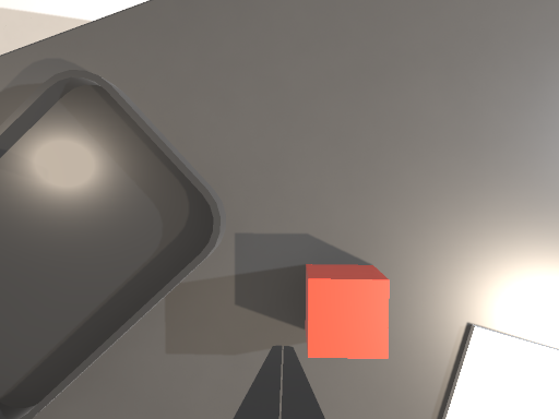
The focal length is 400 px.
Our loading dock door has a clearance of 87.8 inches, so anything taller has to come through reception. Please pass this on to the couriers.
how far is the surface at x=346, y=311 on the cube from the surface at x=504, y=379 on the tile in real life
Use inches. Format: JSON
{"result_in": 4.7}
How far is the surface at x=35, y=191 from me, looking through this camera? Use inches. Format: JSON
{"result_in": 9.7}
